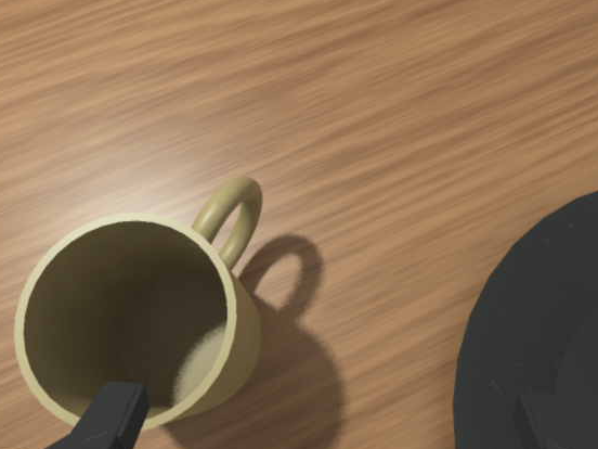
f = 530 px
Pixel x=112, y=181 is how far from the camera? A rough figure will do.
0.3 m
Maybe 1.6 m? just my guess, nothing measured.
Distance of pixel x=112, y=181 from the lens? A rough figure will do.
0.3 m
